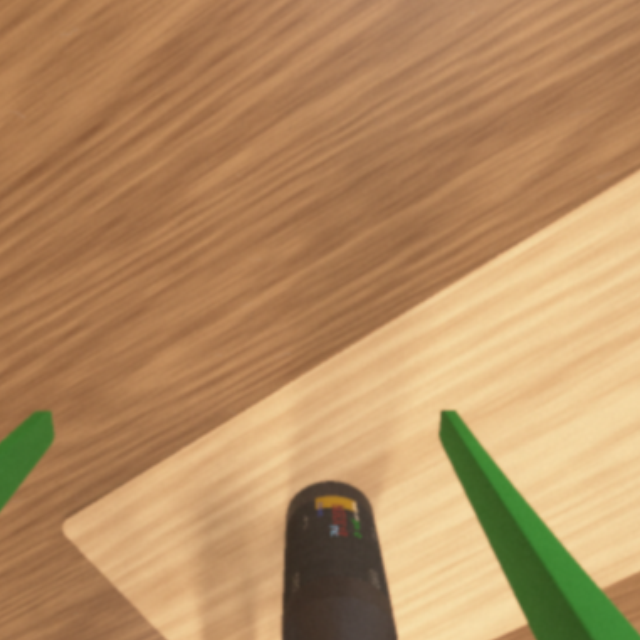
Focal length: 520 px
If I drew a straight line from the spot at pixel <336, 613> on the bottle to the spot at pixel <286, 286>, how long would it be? Around 16 centimeters, point to point.
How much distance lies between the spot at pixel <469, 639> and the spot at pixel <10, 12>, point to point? I get 46.3 centimeters.
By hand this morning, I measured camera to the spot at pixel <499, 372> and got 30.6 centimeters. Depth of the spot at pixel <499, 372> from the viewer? It's 30.6 centimeters away.
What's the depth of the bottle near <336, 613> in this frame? That's 24.2 centimeters.
